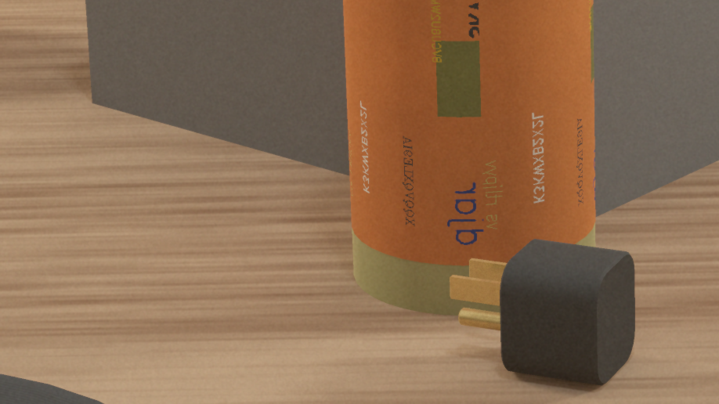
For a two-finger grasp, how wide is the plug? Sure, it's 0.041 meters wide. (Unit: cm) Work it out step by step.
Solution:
True span ≈ 4.1 cm (as stated)
Answer: 4.1 cm
